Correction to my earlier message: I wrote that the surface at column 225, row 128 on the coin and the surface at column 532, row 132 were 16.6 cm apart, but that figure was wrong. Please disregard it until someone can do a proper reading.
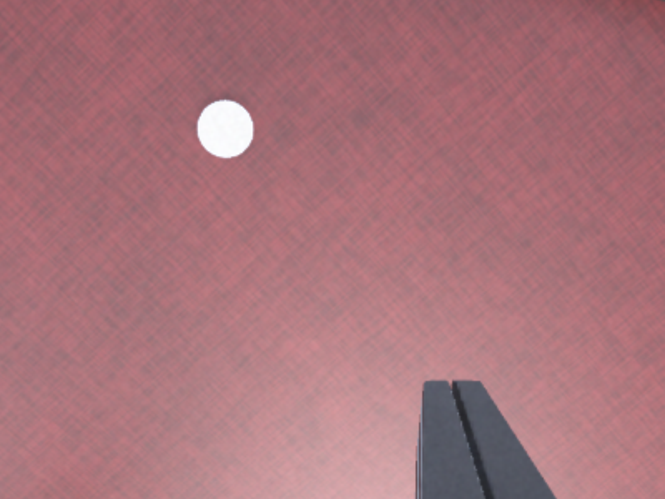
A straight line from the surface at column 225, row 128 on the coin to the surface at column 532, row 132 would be 13.4 cm long.
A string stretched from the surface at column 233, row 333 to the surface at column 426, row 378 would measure 9.4 cm.
